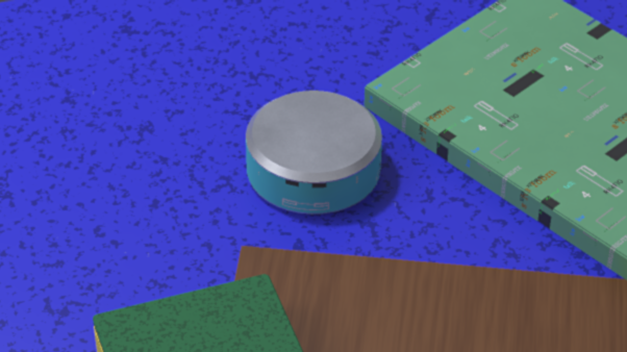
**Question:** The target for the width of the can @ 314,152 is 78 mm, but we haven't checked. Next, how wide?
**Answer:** About 83 mm.

